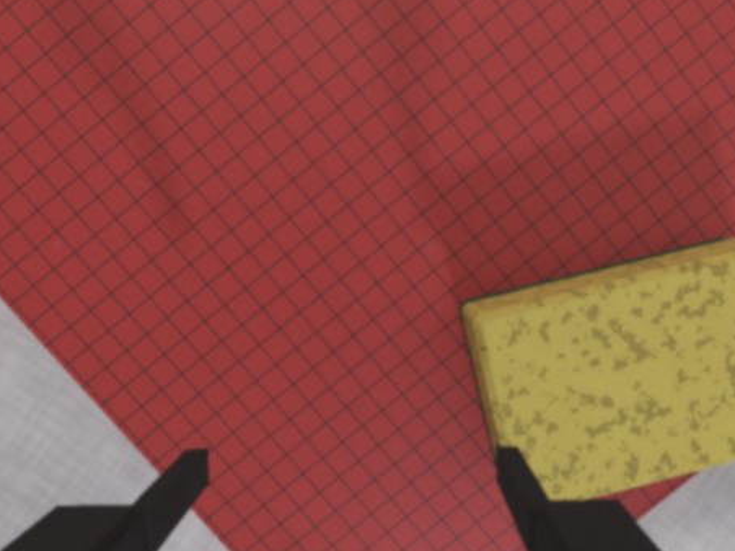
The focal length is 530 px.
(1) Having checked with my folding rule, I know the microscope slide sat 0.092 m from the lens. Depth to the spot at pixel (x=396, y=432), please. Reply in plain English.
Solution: Relative to the camera, the spot at pixel (x=396, y=432) sits at a depth of 0.174 m.
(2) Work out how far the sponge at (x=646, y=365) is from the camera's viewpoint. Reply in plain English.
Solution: The distance between the lens and the sponge at (x=646, y=365) is 0.14 m.
